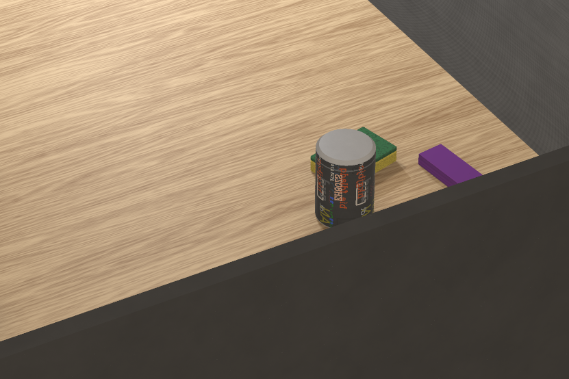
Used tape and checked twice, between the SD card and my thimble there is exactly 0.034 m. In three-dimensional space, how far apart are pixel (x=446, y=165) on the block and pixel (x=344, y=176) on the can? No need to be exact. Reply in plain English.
Straight-line distance, pixel (x=446, y=165) on the block to pixel (x=344, y=176) on the can: 0.2 m.
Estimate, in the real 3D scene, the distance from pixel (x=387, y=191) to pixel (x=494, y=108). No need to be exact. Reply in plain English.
Pixel (x=387, y=191) and pixel (x=494, y=108) are 0.6 m apart.
